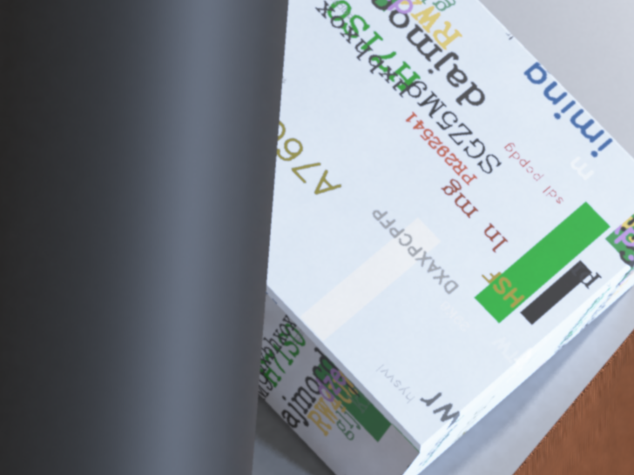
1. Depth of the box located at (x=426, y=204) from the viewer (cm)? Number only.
82.1
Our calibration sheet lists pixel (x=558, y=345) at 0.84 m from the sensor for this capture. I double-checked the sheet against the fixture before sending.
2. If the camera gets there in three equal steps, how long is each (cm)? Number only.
28
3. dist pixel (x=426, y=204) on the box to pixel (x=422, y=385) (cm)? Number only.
3.5
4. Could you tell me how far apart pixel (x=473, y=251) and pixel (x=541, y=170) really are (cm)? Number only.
2.2
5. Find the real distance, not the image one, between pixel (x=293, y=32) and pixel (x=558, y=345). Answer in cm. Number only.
7.5
